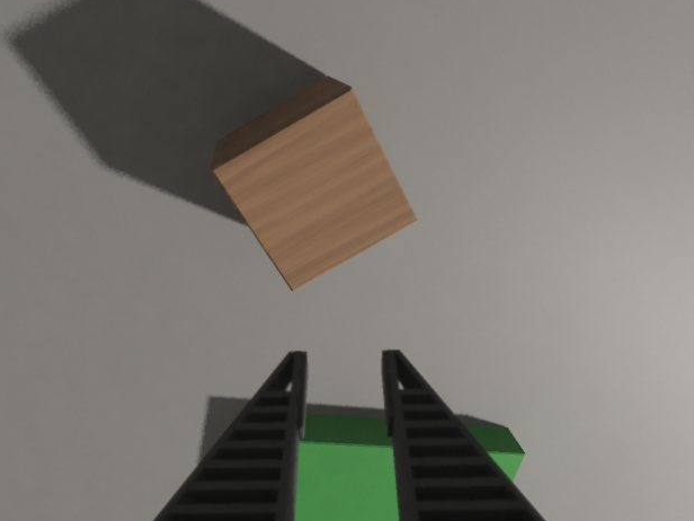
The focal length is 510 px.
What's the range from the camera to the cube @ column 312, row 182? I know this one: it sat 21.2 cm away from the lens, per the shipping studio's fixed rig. The camera depth at the cube @ column 312, row 182 is 21.2 cm.
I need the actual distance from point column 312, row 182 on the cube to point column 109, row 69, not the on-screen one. The Euclidean distance from point column 312, row 182 on the cube to point column 109, row 69 measures 11.6 cm.
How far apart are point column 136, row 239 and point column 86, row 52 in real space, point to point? The straight-line distance between point column 136, row 239 and point column 86, row 52 is 9.3 cm.
